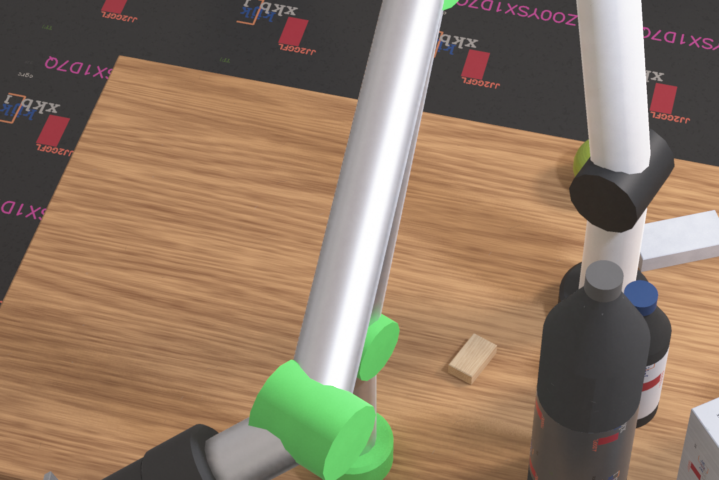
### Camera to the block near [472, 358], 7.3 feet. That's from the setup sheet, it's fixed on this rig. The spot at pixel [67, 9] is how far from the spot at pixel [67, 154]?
1.3 feet

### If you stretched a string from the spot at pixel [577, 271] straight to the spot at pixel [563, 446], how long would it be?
1.1 feet

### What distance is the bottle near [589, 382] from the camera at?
6.2 feet

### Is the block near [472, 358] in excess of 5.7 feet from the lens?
yes

